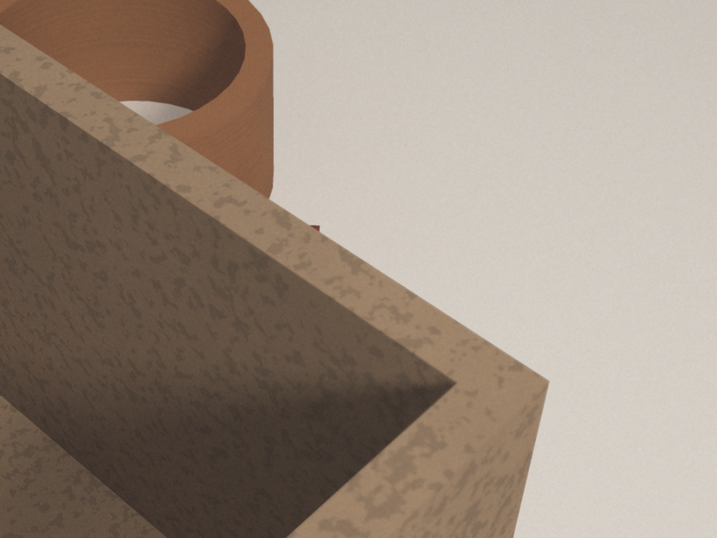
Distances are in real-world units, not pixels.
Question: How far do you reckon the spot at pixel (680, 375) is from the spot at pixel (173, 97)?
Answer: 18.7 cm

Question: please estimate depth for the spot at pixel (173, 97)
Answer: 42 cm

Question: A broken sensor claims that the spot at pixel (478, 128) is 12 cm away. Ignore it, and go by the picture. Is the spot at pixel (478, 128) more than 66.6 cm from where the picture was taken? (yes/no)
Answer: no

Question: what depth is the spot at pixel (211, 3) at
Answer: 38.4 cm

